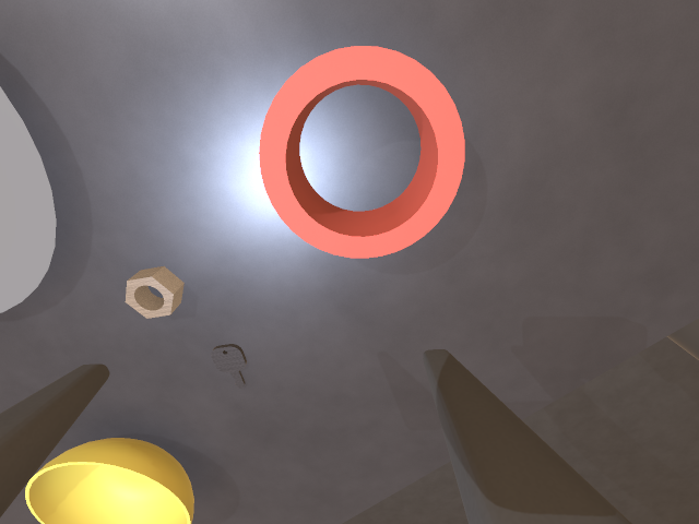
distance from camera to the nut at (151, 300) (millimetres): 253
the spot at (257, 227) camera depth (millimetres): 235
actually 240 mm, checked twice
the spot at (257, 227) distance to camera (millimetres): 240
